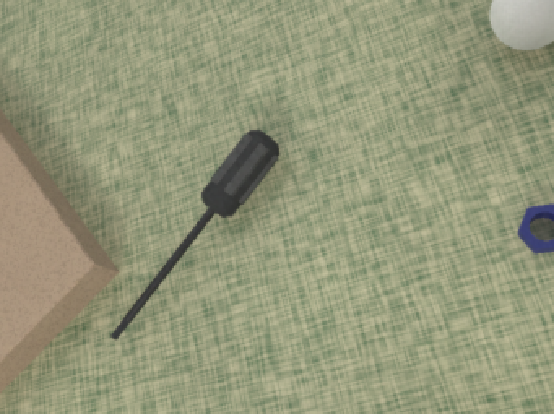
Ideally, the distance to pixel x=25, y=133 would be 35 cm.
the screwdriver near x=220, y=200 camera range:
24.7 cm
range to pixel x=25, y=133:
32 cm
